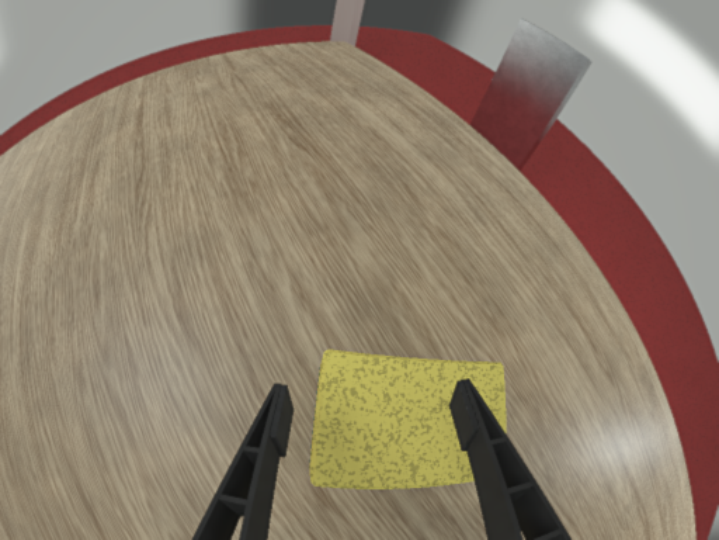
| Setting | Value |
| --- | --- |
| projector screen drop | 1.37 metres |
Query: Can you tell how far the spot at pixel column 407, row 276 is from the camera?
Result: Depth: 0.21 metres.
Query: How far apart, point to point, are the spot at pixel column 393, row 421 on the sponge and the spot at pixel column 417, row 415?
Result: 0.013 metres or so.
